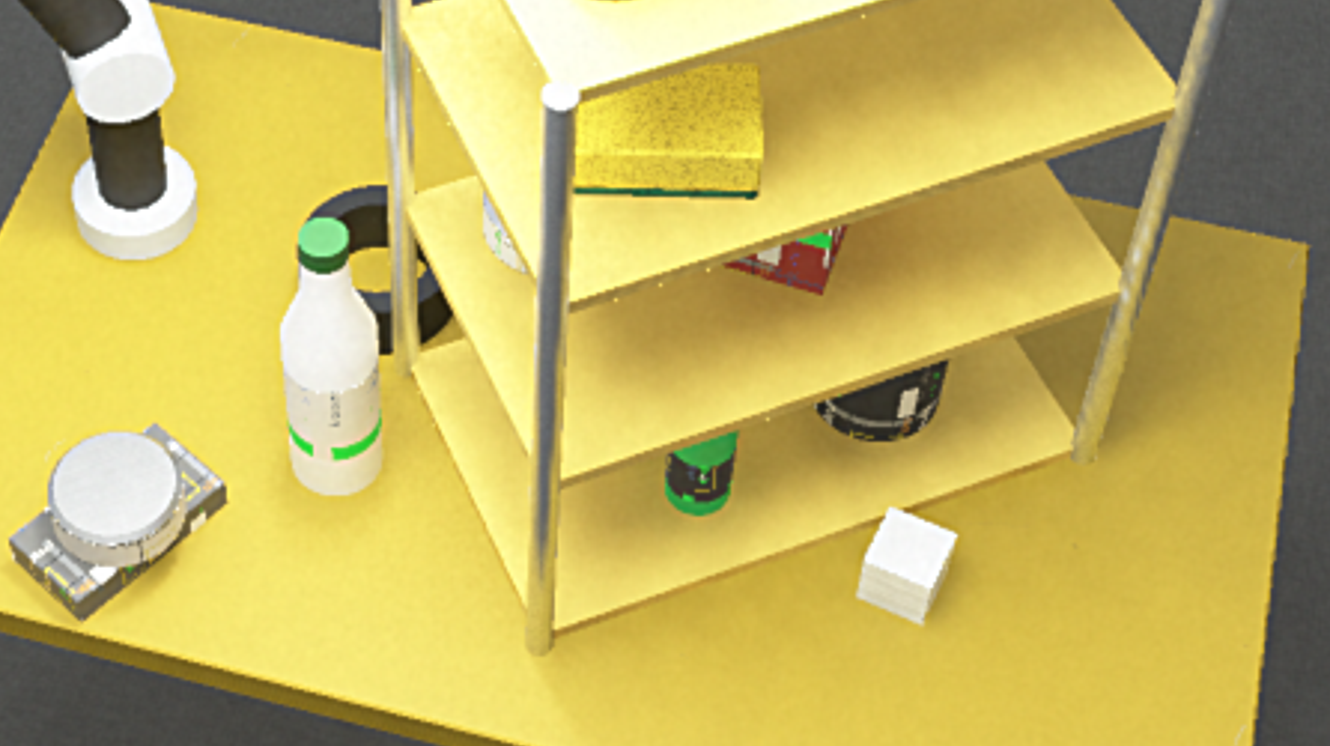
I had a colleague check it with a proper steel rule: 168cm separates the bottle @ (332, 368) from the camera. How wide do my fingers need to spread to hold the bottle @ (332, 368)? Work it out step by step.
Depth: about 168.0 cm, as given
Opposite edges: (285, 358), (377, 354)
Span in the image = sqrt((377 - 285)^2 + (358 - 354)^2) = 92 px
Focal length: about 2750 px
Physical span = depth * span in the image / focal length = 168.0 * 92 / 2750 = 5.6 cm
